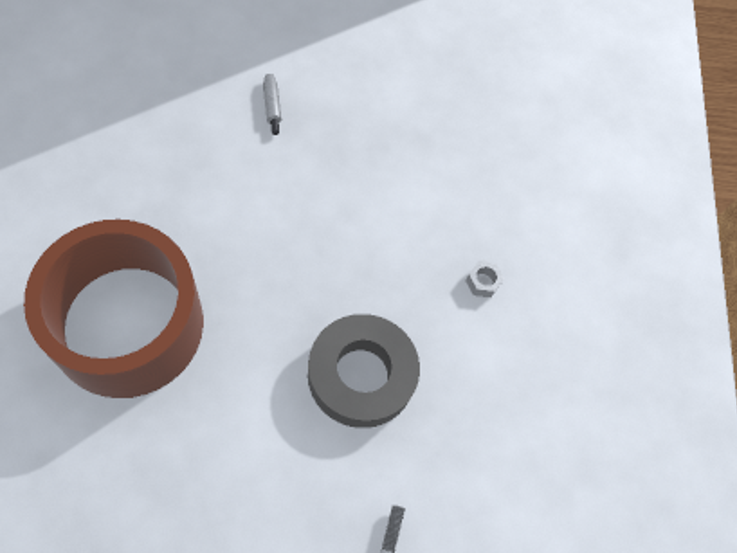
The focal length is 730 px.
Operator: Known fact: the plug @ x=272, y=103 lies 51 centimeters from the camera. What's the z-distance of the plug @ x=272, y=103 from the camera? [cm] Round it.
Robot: 51 centimeters
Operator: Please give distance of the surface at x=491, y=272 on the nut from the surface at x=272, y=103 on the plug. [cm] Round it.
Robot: approx. 19 centimeters
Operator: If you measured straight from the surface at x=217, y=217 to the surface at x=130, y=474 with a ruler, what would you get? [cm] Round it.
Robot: approx. 17 centimeters
